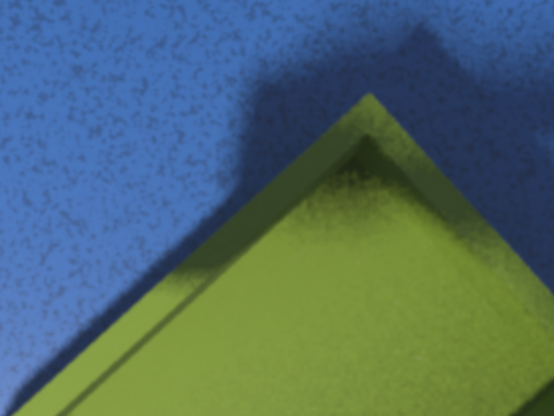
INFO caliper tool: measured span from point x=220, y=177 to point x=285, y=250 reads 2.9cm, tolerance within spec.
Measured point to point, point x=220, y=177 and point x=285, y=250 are 2.9cm apart.
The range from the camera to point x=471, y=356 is 25.6cm.
